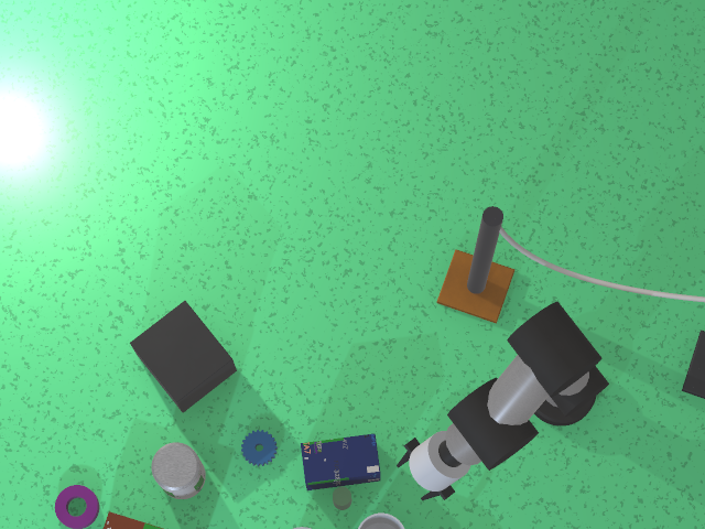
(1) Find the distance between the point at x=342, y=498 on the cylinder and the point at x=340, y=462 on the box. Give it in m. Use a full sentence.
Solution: The distance from the point at x=342, y=498 on the cylinder to the point at x=340, y=462 on the box is 0.06 meters.
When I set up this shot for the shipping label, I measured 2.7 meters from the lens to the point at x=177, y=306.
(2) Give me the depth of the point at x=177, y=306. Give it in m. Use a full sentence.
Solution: Along the camera's viewing axis, the point at x=177, y=306 is 2.7 meters out.
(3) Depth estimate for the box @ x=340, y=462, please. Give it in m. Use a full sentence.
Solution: The distance between the lens and the box @ x=340, y=462 is 2.64 meters.
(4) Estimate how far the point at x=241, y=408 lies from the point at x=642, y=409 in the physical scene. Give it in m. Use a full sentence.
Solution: Between the point at x=642, y=409 and the point at x=241, y=408, the distance is 0.64 meters.
